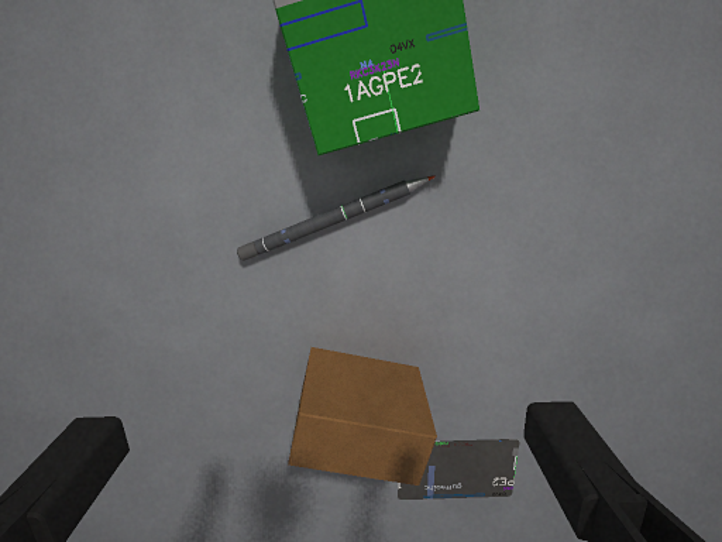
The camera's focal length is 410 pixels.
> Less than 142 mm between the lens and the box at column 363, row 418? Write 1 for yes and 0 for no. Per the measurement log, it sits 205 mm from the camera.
0
